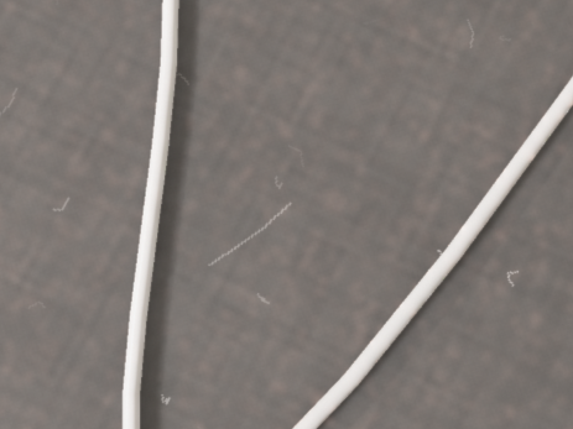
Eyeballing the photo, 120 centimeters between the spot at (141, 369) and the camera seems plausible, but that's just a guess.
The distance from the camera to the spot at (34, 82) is 66.9 centimeters.
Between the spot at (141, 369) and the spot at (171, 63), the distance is 8.5 centimeters.
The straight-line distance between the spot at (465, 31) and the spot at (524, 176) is 4.4 centimeters.
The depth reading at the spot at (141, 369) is 64 centimeters.
